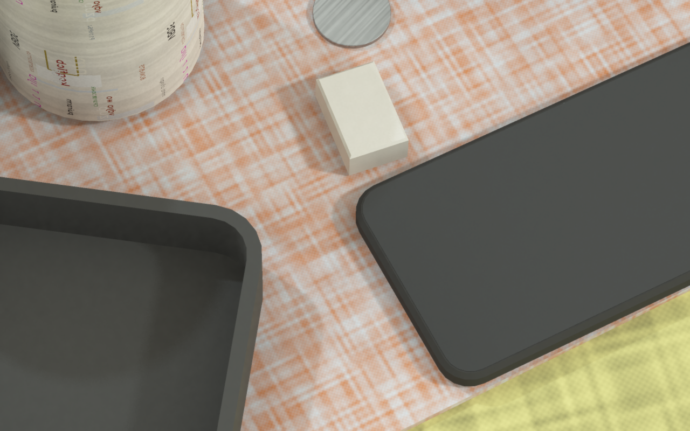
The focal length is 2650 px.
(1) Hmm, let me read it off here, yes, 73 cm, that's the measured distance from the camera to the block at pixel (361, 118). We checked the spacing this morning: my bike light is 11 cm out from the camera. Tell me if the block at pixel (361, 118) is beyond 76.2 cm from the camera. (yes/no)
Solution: No
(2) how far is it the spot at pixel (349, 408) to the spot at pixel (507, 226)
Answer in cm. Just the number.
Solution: 6.7
